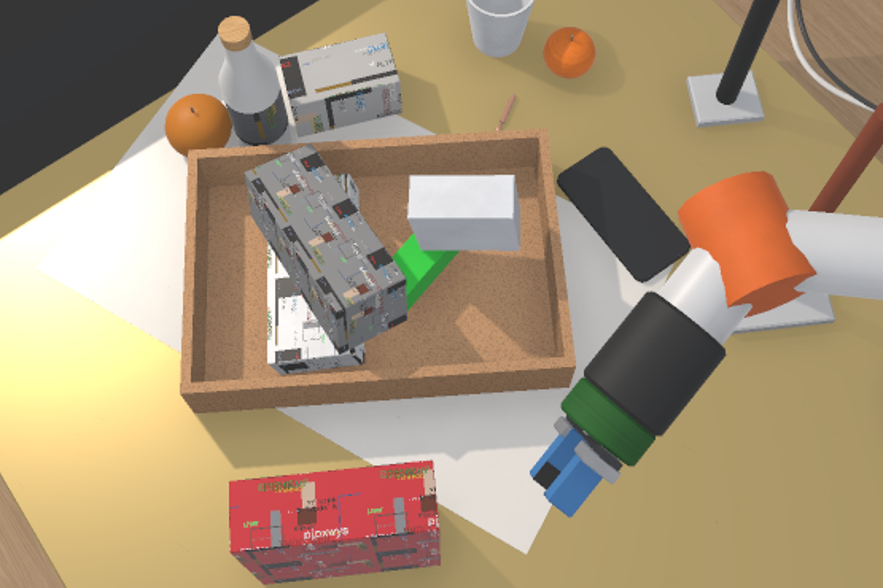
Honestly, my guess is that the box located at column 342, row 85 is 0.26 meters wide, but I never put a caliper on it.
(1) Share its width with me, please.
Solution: Approximately 0.12 meters
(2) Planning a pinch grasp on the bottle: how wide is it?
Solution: Approximately 0.06 meters
